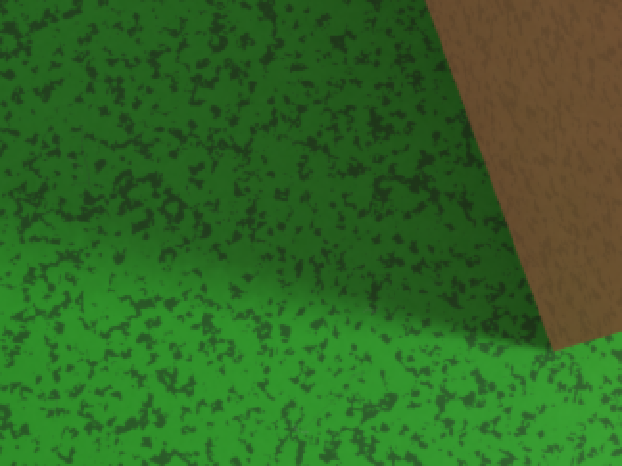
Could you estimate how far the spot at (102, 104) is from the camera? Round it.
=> 12 in
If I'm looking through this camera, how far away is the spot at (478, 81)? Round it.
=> 12 in
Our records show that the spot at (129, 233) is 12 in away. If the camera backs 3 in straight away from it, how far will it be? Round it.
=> 15 in
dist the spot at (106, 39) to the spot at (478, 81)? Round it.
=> 3 in
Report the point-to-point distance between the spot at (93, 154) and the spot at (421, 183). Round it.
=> 3 in
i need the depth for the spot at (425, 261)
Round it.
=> 12 in
